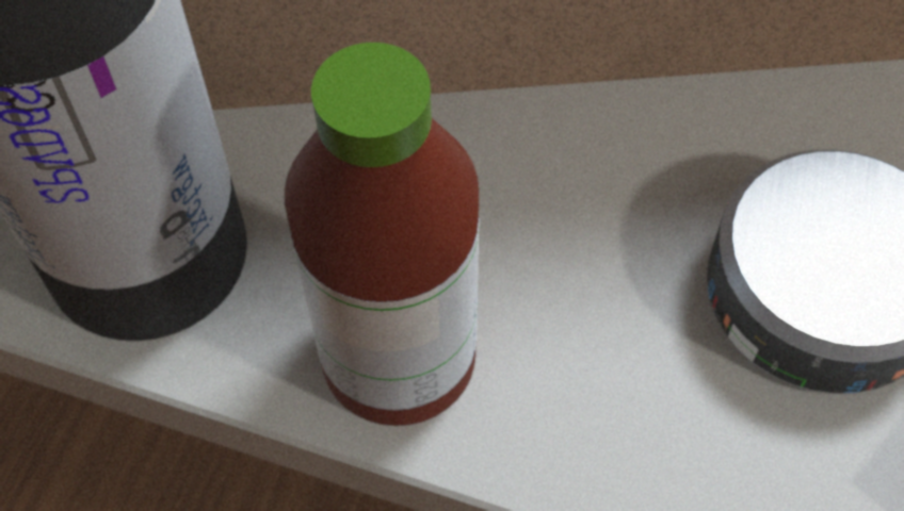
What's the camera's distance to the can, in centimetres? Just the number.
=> 42.5
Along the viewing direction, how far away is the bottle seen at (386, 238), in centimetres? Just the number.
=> 33.5
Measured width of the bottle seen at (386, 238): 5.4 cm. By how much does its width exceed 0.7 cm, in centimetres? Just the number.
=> 4.7
